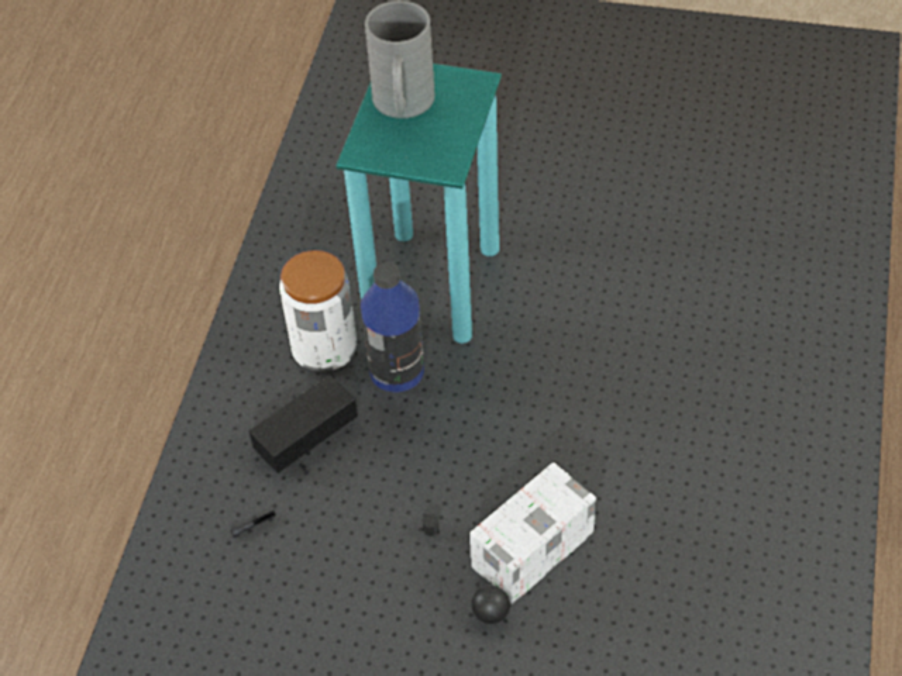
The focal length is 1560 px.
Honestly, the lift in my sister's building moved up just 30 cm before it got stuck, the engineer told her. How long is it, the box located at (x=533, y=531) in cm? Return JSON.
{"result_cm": 15}

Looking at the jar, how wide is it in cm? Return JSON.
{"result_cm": 8}

